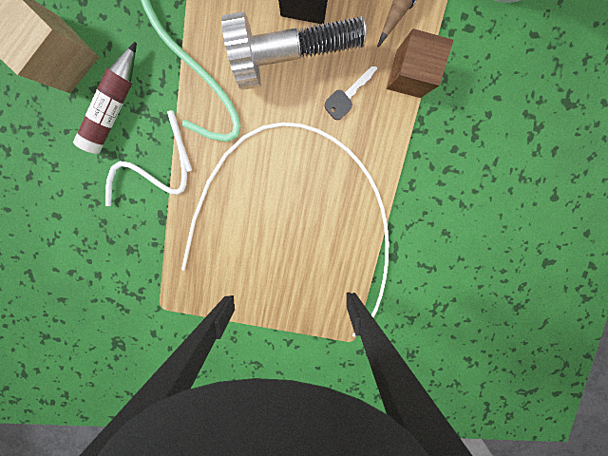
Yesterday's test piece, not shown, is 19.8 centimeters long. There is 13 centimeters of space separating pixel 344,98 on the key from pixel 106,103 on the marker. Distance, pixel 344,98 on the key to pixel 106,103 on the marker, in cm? 13 centimeters
